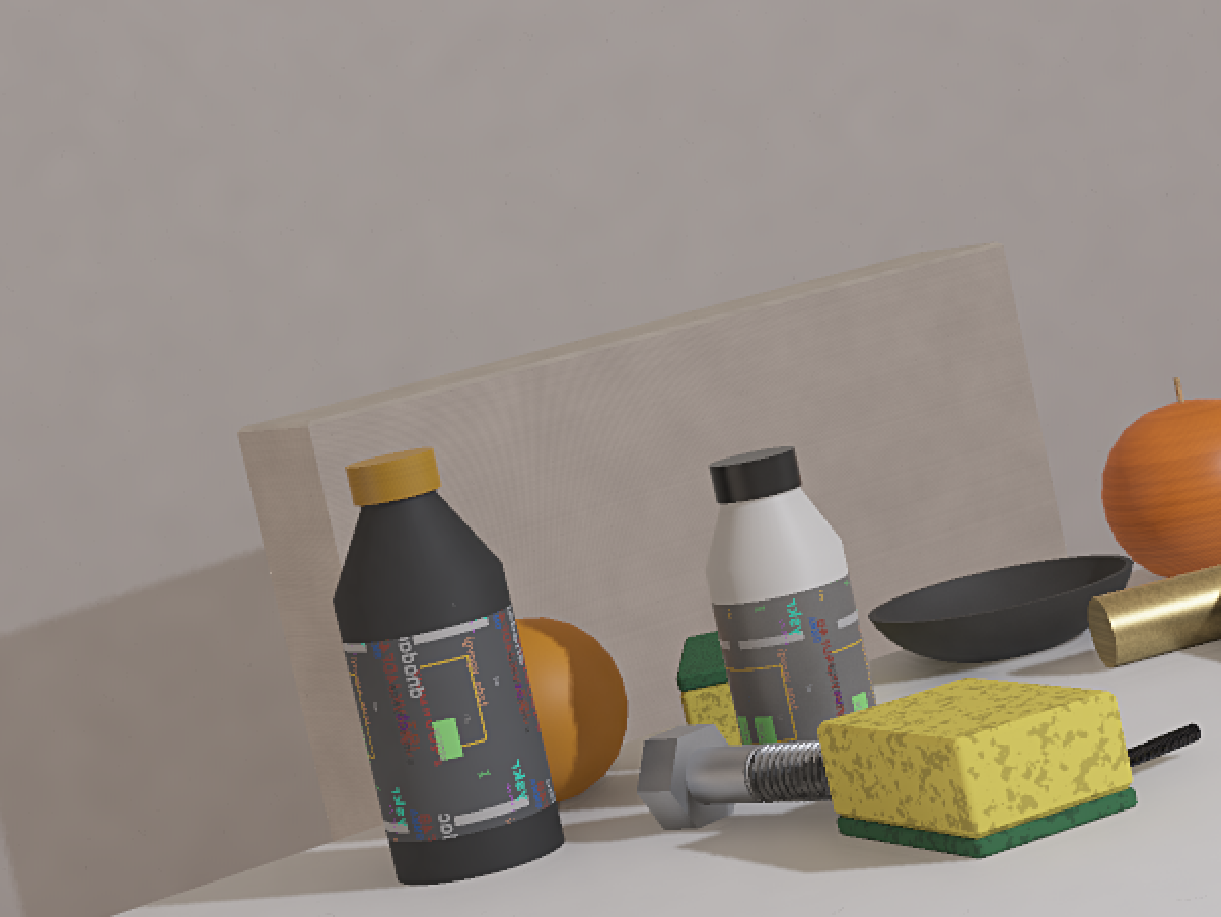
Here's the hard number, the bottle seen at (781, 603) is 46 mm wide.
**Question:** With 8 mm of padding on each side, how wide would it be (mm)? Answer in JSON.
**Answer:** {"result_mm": 62}

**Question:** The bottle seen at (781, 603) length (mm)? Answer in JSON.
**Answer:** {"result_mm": 99}

